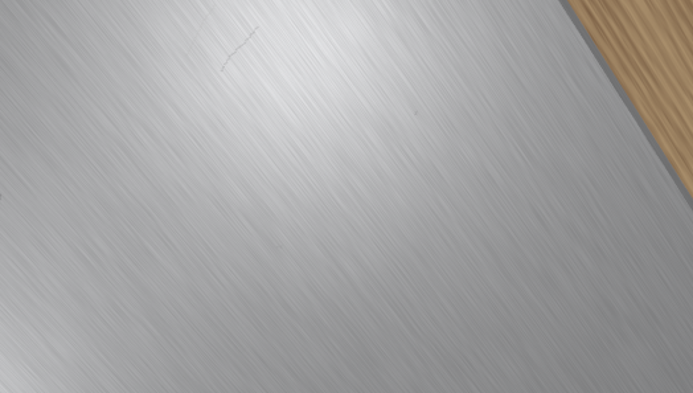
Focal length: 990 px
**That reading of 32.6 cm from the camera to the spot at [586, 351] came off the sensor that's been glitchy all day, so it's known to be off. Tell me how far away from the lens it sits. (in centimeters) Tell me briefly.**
I'd estimate 29.4 cm.

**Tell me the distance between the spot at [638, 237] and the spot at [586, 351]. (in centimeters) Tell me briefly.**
Roughly 3.9 cm.

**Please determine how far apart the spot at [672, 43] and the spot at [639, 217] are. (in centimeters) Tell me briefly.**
Looks like 98.5 cm.

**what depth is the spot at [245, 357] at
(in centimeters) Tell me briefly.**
Close to 29.7 cm.

